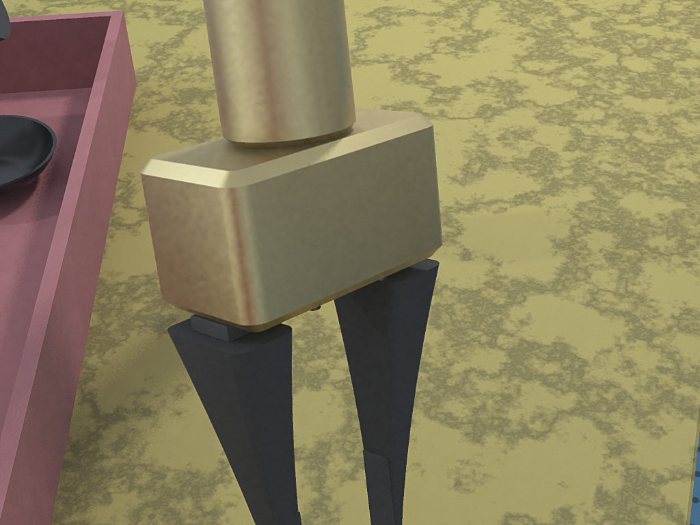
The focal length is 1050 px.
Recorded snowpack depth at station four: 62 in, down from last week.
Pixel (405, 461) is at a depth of 17.4 in.
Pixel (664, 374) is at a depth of 26.7 in.
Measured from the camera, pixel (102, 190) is 32.1 in away.
